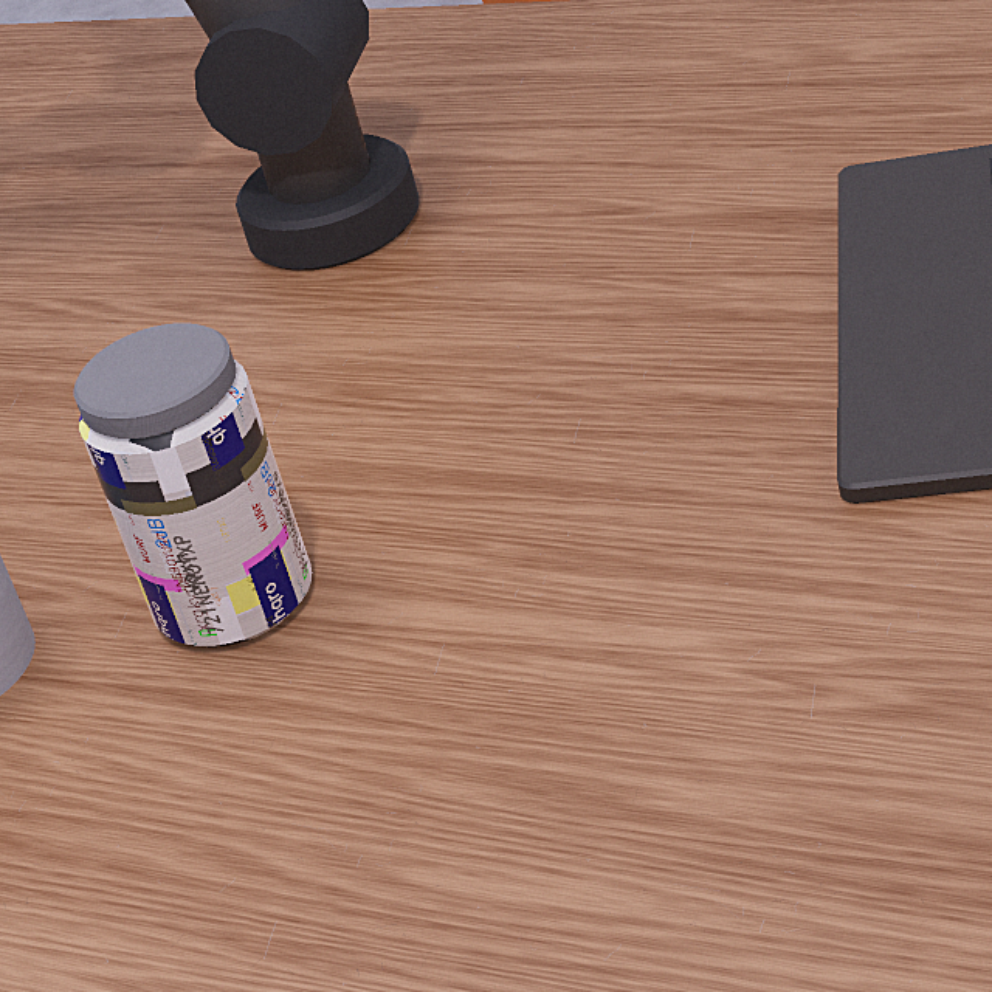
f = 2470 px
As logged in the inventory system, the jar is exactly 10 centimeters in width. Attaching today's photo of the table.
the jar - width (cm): 10
